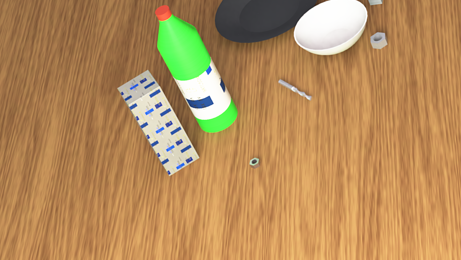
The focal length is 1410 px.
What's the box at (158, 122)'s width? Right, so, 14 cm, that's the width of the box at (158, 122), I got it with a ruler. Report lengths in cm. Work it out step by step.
Actual size ≈ 14.0 cm (given)
So the width is 14.0 cm.
